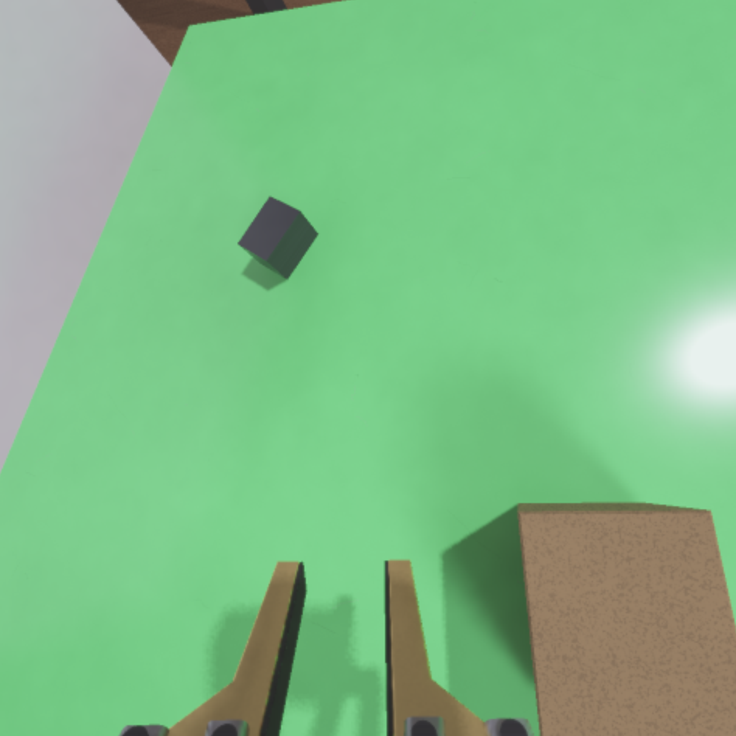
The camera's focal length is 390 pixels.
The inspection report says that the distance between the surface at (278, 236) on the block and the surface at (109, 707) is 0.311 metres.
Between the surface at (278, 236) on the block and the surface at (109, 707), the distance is 0.311 metres.
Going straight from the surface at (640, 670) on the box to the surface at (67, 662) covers 0.335 metres.
